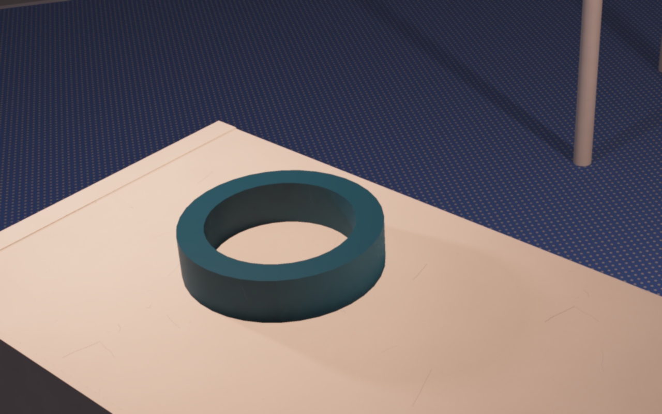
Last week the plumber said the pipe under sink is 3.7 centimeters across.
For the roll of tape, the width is 10 centimeters.
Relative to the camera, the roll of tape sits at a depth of 53.7 centimeters.
